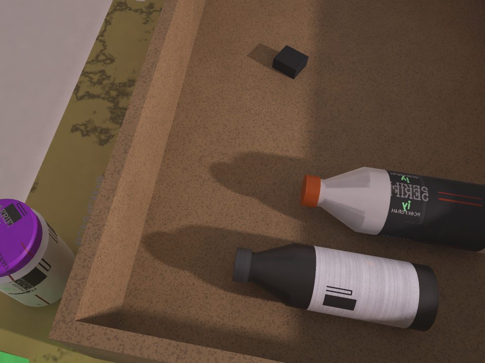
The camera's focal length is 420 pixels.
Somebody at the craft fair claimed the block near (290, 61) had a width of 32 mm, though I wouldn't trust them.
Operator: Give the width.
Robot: about 35 mm
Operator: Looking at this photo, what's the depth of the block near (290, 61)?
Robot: about 505 mm
